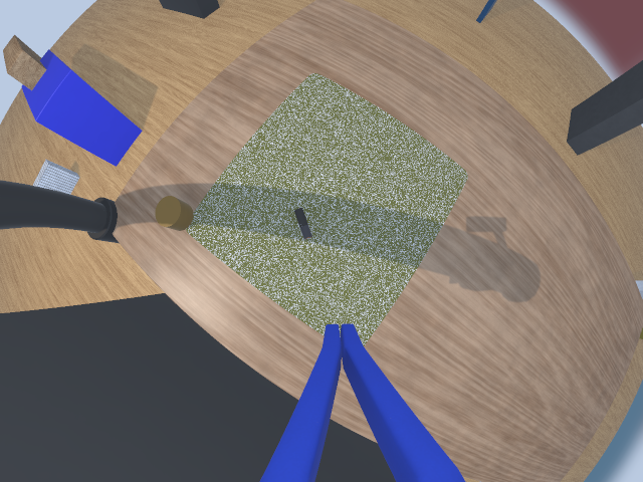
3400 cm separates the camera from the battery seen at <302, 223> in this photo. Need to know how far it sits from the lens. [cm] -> Roughly 42 cm. The 3400 cm figure must have the wrong number or unit.
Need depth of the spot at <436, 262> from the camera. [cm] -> about 43.2 cm
